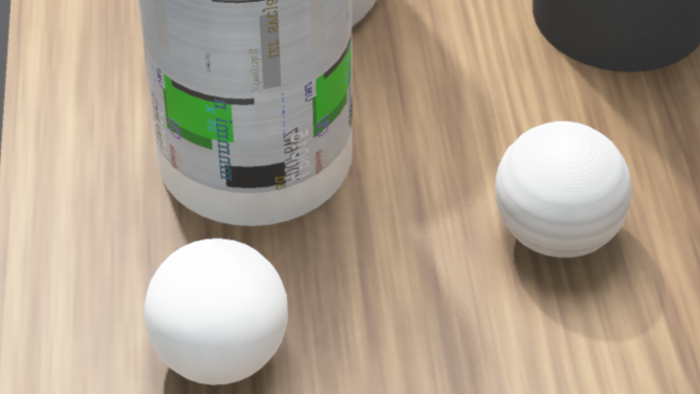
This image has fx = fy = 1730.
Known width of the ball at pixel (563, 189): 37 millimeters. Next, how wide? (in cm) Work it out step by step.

Actual span = 3.7 cm (your figure)
Answer: 3.7 cm
